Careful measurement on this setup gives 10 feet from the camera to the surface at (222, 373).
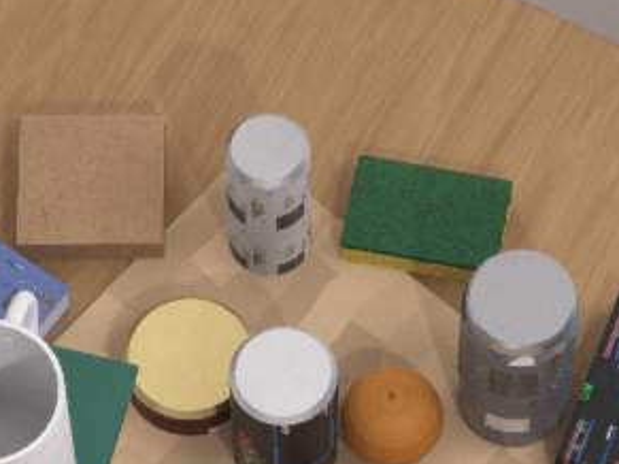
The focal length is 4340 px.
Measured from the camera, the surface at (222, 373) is 10 feet away.
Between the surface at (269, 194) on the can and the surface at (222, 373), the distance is 0.5 feet.
